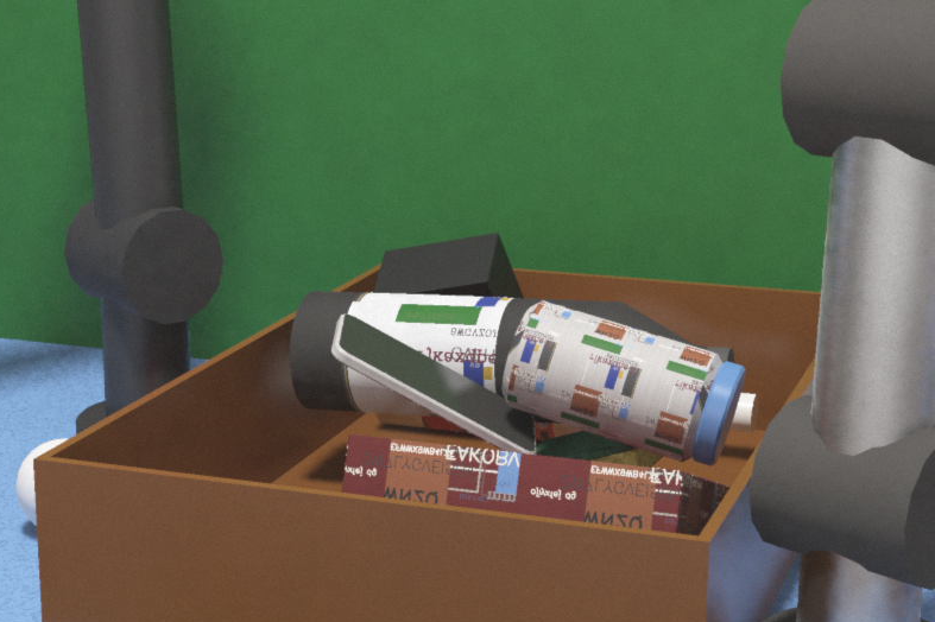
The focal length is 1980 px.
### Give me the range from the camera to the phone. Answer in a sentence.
It's 1.3 metres away.

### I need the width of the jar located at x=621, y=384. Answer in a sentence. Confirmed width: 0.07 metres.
It's 0.07 metres.

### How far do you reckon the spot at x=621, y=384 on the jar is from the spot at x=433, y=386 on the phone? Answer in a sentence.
It comes to 0.12 metres.

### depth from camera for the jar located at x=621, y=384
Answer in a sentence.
It's 1.24 metres away.

